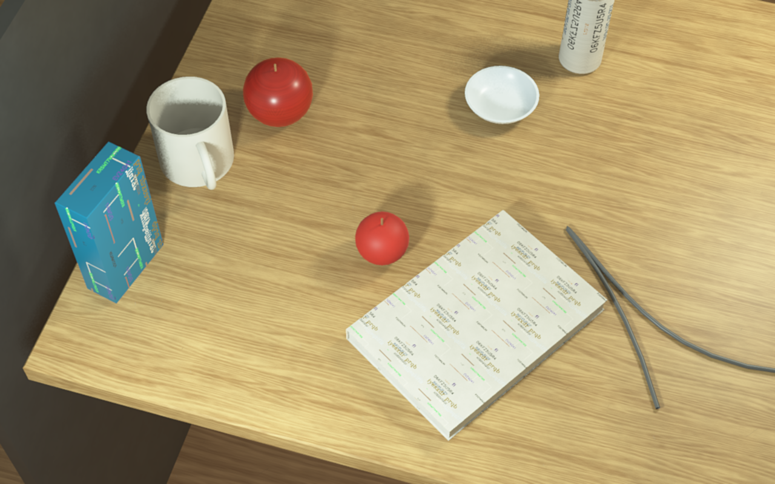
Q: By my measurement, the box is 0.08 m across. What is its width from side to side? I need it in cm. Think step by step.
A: Actual size = 8.0 cm (your figure)
Answer: 8.0 cm
